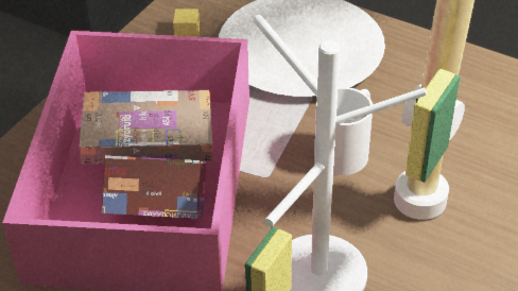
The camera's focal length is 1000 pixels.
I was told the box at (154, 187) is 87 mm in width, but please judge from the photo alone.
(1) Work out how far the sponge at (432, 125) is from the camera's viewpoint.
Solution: 1106 mm
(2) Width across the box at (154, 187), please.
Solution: 74 mm
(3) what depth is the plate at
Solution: 1655 mm
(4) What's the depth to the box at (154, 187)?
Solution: 1310 mm
